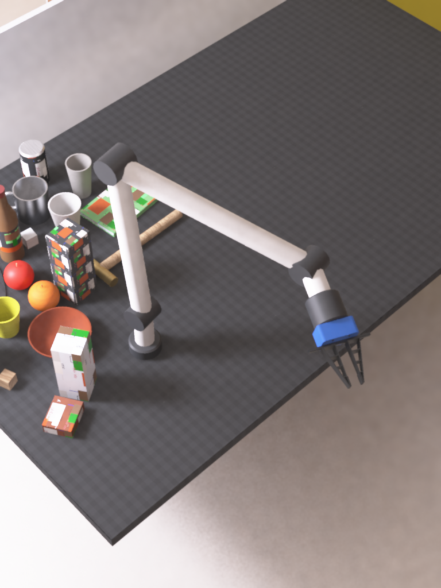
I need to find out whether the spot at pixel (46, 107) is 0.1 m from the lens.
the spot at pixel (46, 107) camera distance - 3.1 m
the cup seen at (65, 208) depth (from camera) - 2.7 m
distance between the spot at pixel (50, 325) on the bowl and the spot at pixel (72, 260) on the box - 0.2 m
